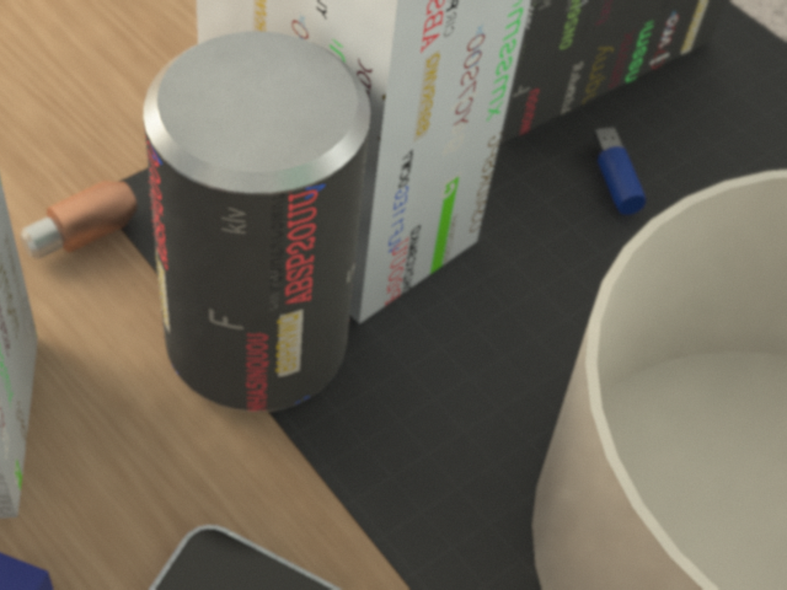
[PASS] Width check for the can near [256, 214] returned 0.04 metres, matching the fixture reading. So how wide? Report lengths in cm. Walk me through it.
Actual size: about 4.0 cm (your figure)
Answer: 4.0 cm
